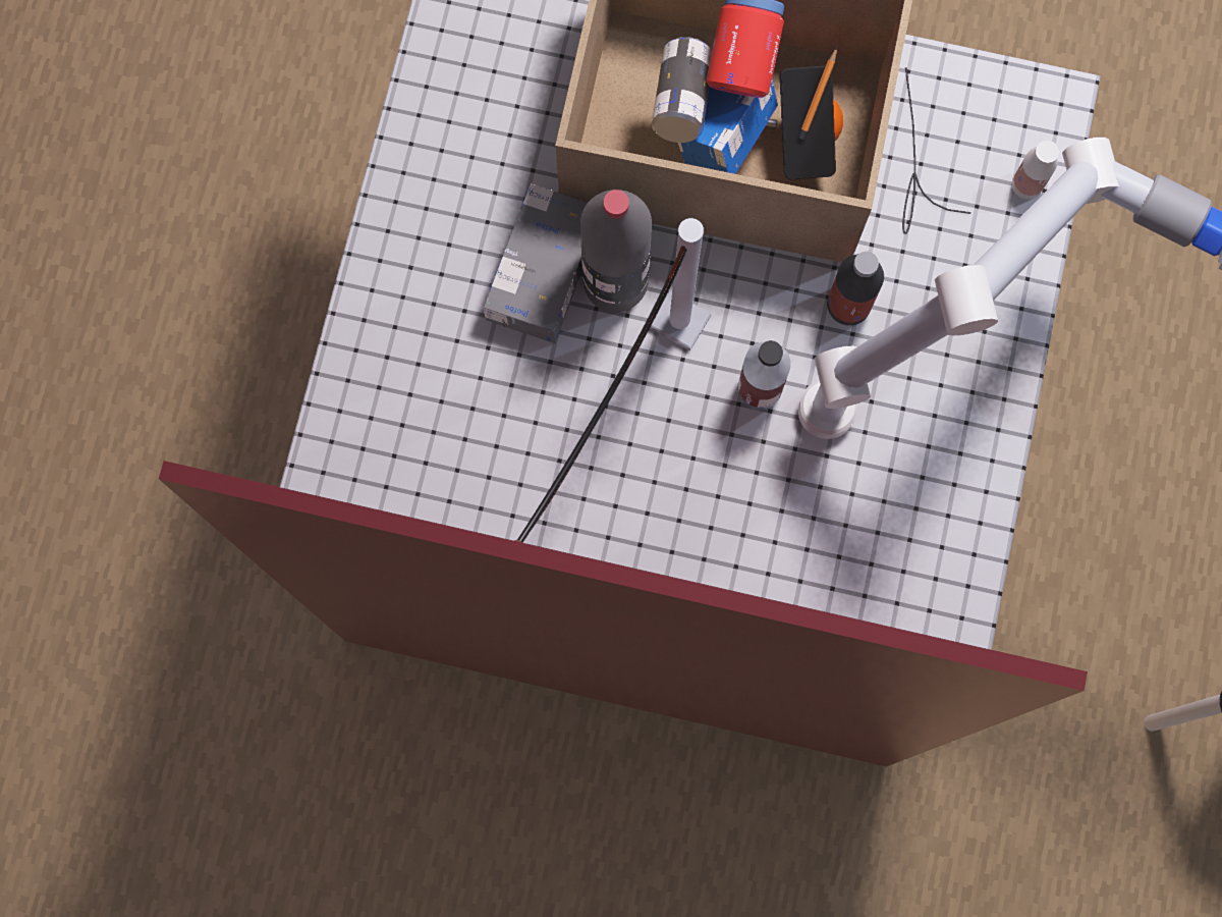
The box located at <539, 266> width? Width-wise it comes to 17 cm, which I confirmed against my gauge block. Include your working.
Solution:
True size ~ 17.0 cm (your figure)
Answer: 17.0 cm
